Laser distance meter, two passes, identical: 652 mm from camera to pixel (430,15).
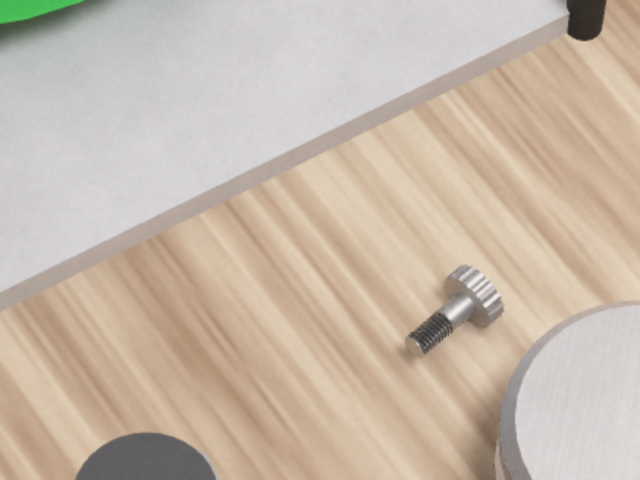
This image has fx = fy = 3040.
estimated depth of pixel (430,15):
652 mm
